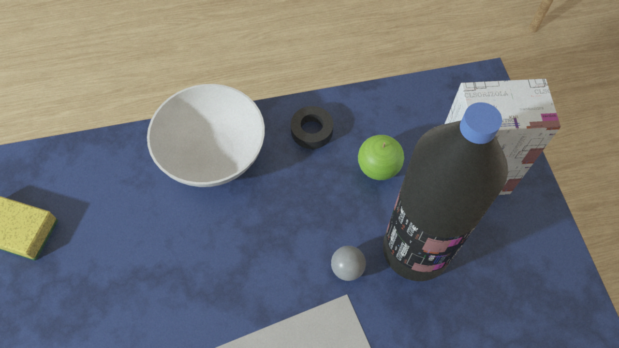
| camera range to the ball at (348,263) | 68.2 cm. |
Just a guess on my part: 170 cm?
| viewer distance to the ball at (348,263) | 68.2 cm. |
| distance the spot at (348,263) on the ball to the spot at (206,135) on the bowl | 28 cm. |
